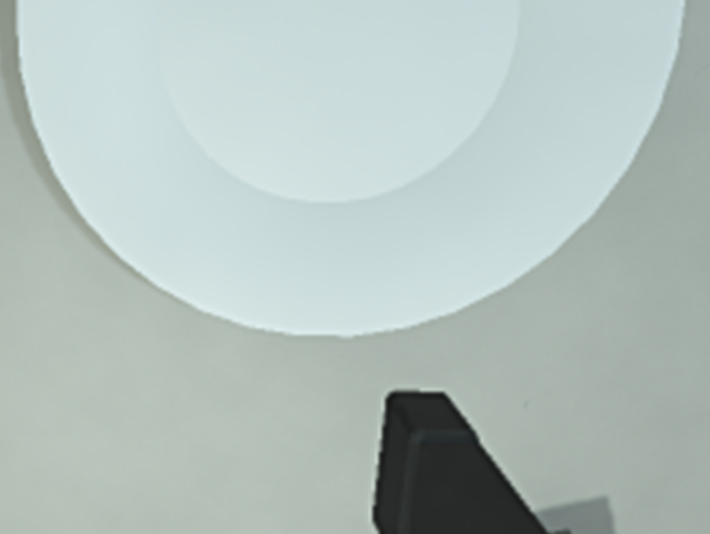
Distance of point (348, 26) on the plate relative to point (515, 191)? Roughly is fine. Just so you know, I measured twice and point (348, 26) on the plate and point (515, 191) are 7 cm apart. 7 cm.
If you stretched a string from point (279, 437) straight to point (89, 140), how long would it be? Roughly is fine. 12 cm.
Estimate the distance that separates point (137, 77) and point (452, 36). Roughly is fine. 9 cm.
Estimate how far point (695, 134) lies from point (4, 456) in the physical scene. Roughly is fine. 25 cm.
